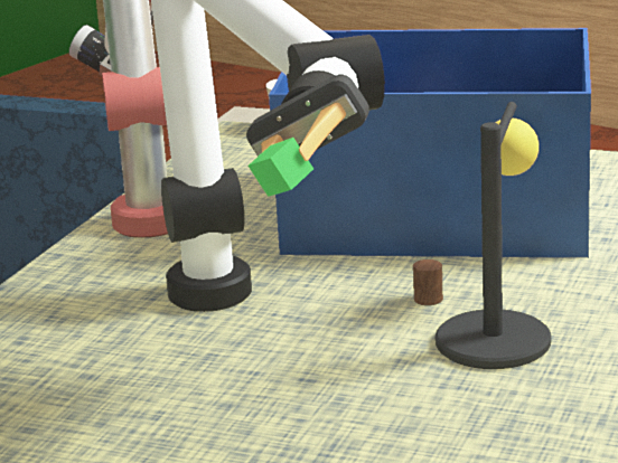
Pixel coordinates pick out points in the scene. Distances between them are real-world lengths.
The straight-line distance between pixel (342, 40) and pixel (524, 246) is 0.5 m.
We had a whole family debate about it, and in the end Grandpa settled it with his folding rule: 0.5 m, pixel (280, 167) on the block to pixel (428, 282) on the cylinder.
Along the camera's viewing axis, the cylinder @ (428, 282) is 1.9 m out.
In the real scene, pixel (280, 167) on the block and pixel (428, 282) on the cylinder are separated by 0.5 m, point to point.
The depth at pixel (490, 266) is 1.7 m.
